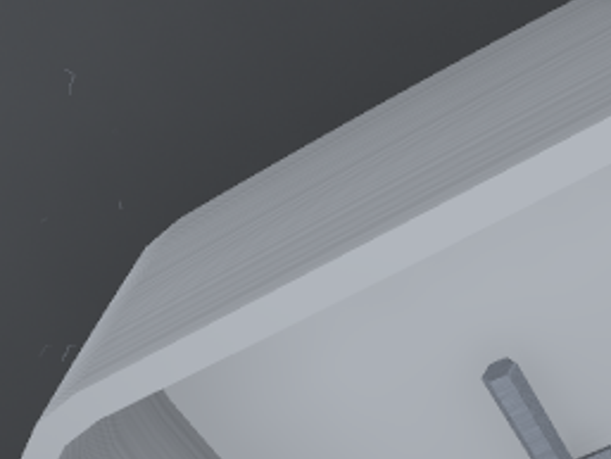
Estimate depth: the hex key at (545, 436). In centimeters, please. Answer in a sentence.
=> The hex key at (545, 436) sits about 16.7 cm away.
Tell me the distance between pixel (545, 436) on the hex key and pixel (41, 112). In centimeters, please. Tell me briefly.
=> About 12 cm.
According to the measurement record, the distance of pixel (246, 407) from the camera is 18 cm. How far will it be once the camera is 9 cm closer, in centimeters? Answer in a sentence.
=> That comes to 9 cm.
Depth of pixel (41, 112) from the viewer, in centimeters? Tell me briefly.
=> Depth: 16 cm.
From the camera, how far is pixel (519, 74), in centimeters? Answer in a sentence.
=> That's 11.9 cm.
